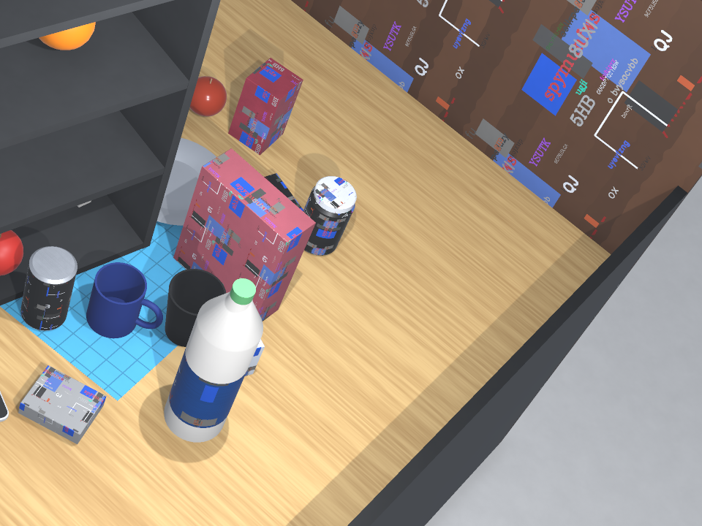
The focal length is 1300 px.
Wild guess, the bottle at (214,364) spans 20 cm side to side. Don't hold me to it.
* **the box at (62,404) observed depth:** 178 cm.
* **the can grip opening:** 6 cm.
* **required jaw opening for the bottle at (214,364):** 8 cm.
